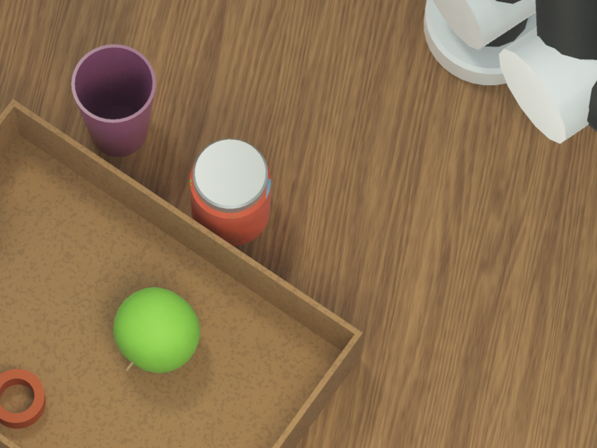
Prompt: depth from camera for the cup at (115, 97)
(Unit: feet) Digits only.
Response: 9.3

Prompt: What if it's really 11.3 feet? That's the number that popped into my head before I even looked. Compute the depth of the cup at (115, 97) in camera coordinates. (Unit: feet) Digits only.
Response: 9.3

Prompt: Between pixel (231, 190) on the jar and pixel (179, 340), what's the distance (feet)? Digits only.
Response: 0.5

